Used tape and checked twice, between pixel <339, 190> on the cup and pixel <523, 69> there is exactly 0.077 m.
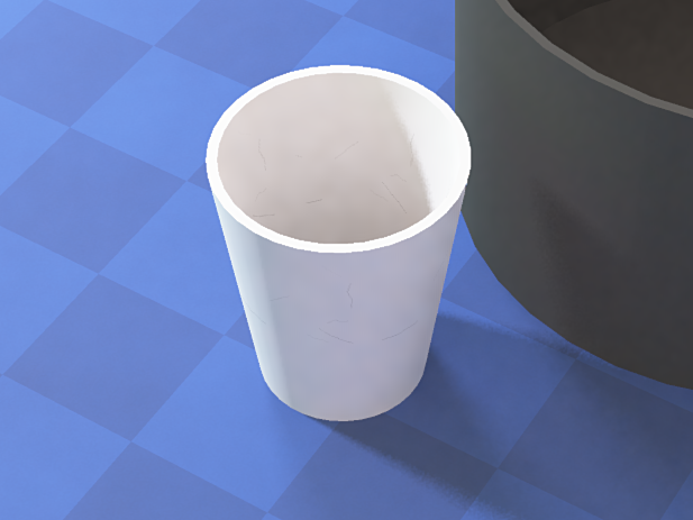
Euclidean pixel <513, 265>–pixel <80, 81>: 0.18 m.
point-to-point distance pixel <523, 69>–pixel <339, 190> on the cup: 0.077 m.
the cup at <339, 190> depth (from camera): 0.632 m.
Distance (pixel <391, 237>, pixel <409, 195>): 0.065 m.
